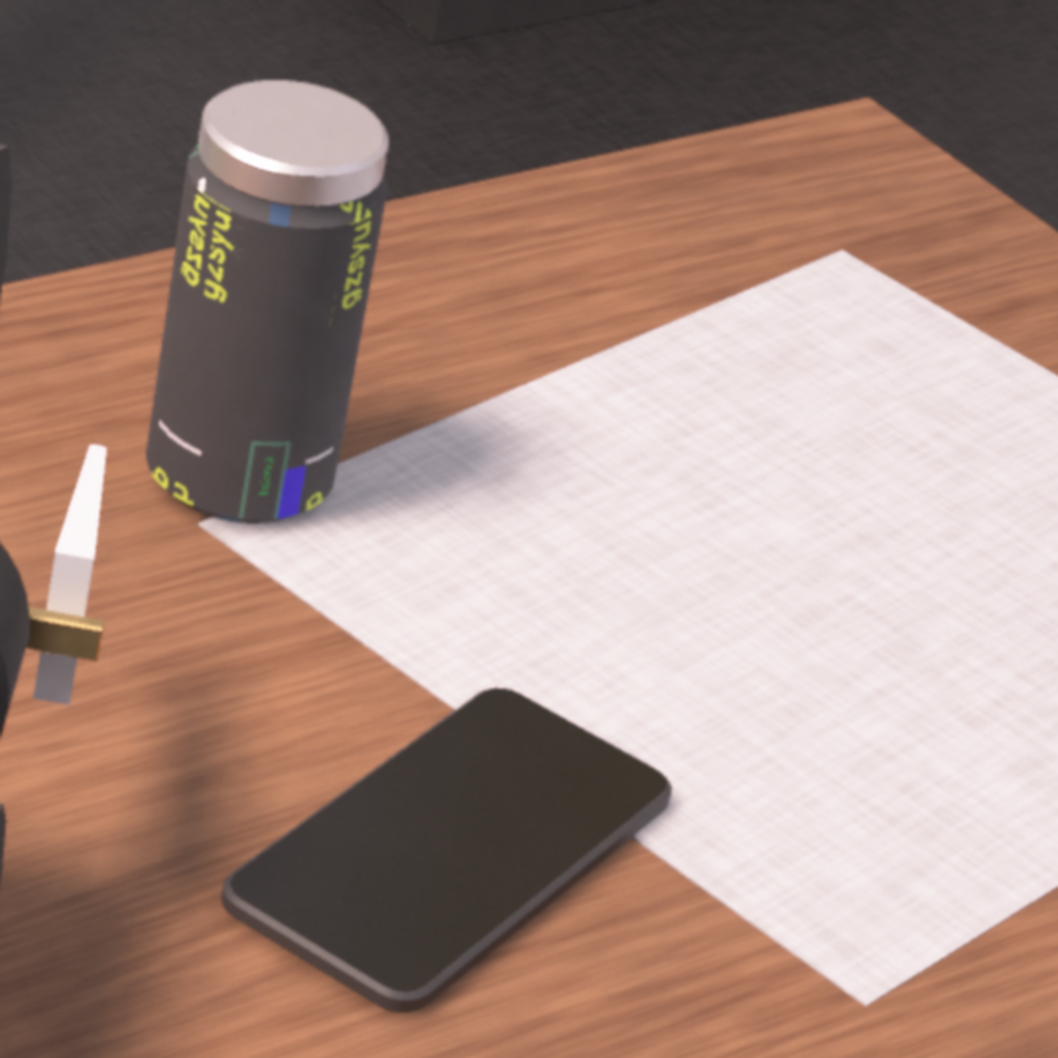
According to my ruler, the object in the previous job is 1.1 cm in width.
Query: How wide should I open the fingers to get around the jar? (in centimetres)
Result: 6.6 cm
